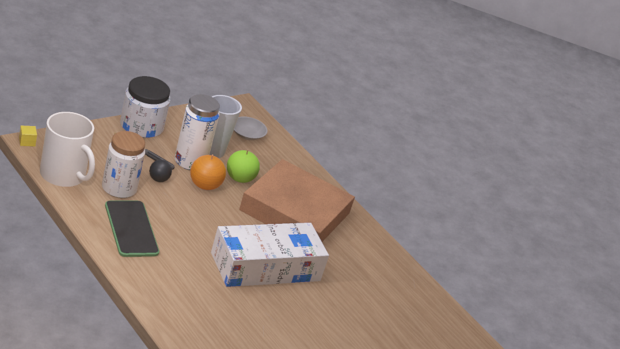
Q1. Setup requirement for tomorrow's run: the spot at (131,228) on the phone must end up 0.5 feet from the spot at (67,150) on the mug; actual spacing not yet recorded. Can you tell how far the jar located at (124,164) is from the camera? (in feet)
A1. 7 feet

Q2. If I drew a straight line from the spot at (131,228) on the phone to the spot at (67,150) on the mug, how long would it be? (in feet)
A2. 0.6 feet

